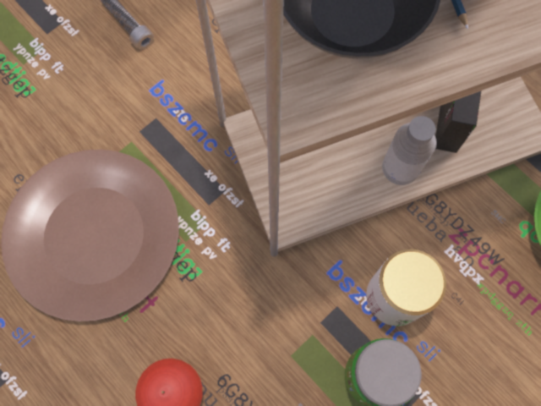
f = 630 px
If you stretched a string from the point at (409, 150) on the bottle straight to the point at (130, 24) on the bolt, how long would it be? 43.7 cm
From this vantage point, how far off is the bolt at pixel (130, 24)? 89 cm
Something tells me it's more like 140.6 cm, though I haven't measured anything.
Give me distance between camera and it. 89 cm
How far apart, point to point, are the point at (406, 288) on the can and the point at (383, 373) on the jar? 9.5 cm
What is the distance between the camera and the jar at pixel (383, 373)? 67.5 cm
